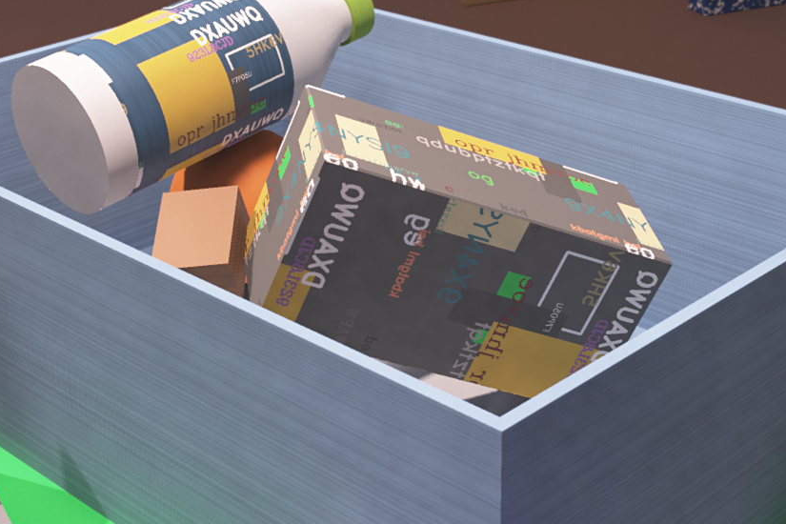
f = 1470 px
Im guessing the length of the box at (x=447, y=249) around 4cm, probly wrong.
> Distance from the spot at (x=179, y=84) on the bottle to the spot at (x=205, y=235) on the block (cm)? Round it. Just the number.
8
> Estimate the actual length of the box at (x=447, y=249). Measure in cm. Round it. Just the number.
15
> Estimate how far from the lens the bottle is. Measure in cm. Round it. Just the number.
60
